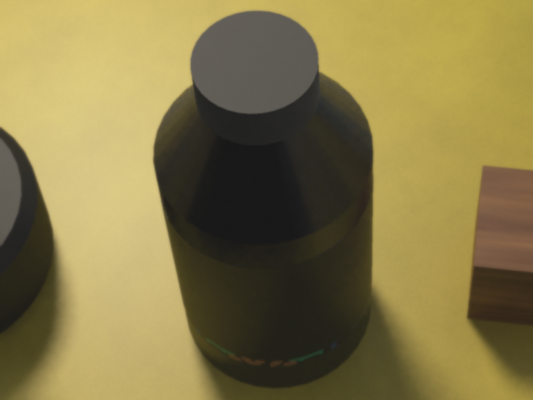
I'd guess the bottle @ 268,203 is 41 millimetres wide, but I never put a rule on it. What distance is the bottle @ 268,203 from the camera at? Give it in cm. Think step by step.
Real span ≈ 5.4 cm
Opposite edges: (161, 201), (372, 197)
Span in pixels = √((372 - 161)² + (201 - 197)²) = 211 px
Focal length ≈ 1480 px
Depth = focal length · real span / span in pixels = 1480 · 5.4 / 211 = 37.9 cm
